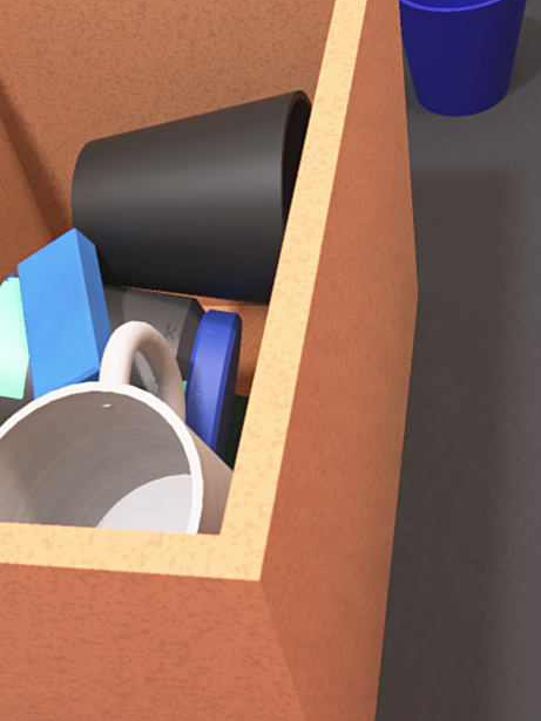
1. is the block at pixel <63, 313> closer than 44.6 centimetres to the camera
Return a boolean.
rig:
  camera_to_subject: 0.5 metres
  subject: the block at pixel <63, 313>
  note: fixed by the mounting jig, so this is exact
false
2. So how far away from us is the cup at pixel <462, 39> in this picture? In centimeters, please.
81.3 centimetres
